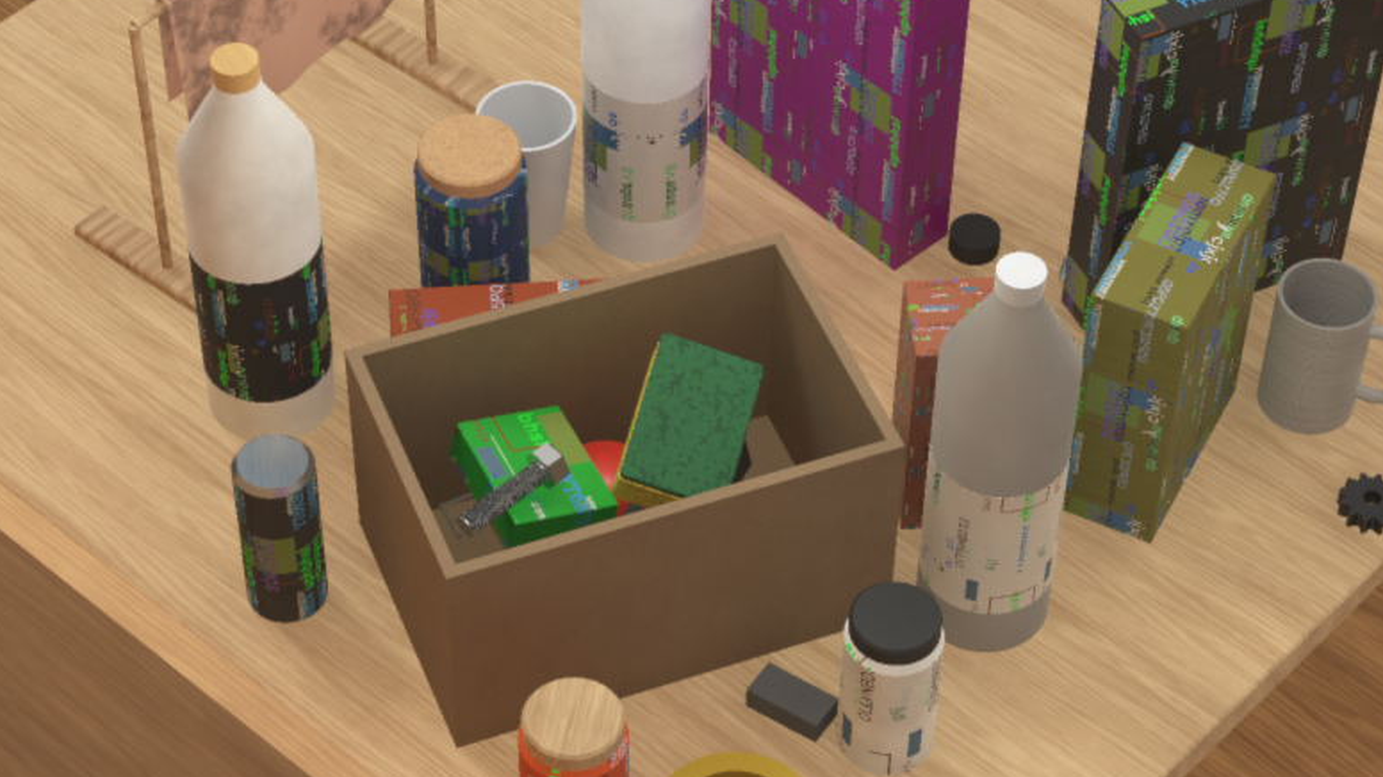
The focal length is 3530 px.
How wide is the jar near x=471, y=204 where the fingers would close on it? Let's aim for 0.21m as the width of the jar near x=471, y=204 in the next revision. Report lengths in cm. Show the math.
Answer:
Distance from the camera ~ 239.0 cm
Edges: (415, 202), (525, 197)
Size in the image = sqrt((525 - 415)**2 + (202 - 197)**2) = 110 px
Real size = distance from the camera * size in the image / focal length = 239.0 * 110 / 3530 = 7.4 cm
